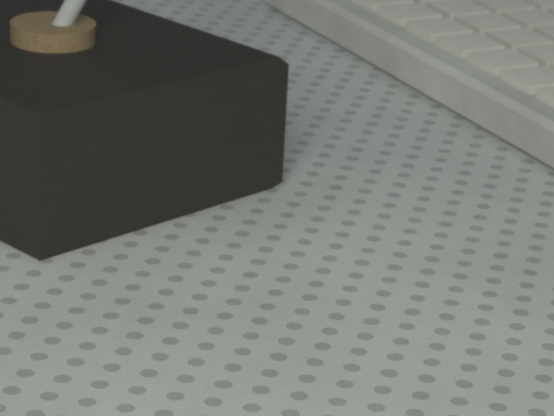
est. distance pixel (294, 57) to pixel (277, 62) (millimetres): 132
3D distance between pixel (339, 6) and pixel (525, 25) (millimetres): 65
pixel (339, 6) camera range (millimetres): 599
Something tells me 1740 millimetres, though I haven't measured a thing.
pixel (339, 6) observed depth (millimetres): 599
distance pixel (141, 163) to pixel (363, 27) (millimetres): 171
